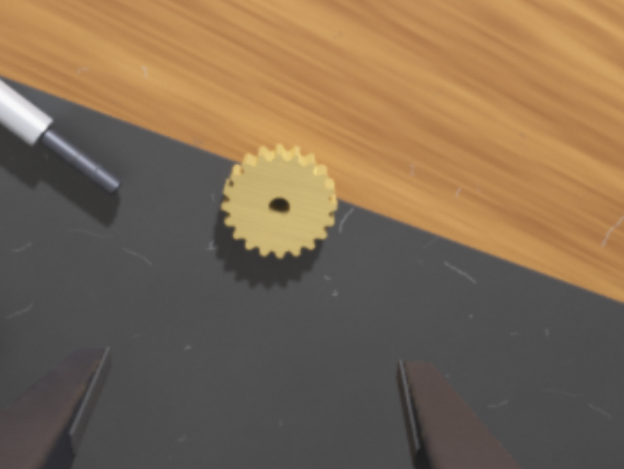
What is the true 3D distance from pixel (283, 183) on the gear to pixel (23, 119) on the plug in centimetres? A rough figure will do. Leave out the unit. 8
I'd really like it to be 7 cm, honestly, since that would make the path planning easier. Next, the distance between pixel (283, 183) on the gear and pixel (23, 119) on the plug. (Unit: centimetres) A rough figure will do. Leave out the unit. 8
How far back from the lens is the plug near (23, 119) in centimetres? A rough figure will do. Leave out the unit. 20
